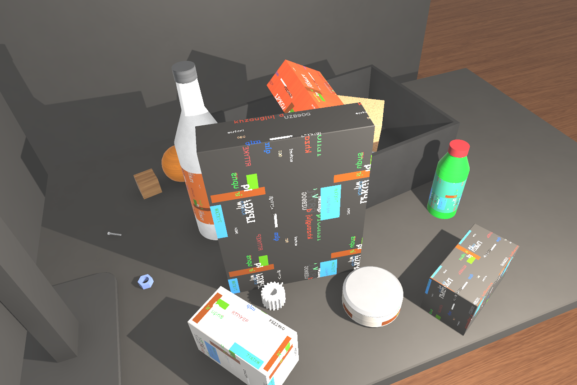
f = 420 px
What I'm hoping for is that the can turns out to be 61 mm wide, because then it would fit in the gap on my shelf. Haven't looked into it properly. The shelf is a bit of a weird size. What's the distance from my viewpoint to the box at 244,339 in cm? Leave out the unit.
50.8

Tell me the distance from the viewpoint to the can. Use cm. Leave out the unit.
59

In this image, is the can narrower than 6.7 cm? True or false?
false

